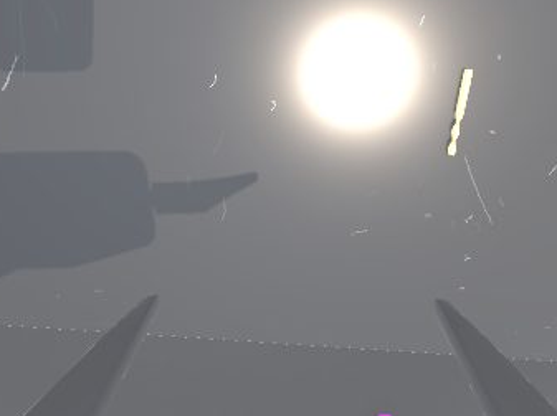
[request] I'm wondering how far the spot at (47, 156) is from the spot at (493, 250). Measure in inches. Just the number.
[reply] 13.2
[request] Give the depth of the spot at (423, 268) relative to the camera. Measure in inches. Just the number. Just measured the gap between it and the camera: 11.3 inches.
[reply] 11.3
